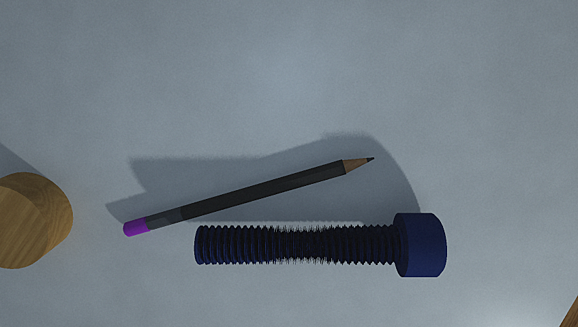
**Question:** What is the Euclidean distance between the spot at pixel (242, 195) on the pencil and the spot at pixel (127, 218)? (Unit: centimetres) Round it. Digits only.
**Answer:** 7

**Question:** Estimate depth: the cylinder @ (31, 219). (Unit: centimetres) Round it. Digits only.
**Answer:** 18

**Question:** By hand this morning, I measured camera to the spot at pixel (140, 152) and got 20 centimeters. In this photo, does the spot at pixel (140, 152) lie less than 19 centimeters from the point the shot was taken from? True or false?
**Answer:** false

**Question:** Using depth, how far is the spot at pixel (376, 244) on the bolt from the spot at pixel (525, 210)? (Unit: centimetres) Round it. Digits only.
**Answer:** 9

